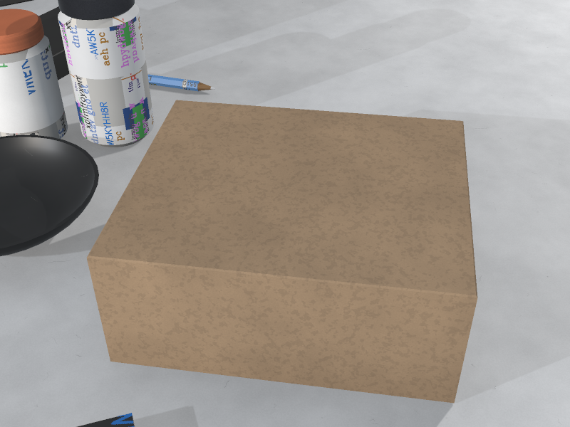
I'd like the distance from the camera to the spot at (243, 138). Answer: about 18in
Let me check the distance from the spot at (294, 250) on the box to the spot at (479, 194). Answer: about 9in
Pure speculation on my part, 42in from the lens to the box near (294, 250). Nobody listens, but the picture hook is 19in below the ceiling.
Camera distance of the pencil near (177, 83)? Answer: about 27in
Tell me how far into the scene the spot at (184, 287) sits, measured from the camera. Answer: about 15in
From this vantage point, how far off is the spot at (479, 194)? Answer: about 22in
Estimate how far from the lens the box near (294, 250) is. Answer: about 15in
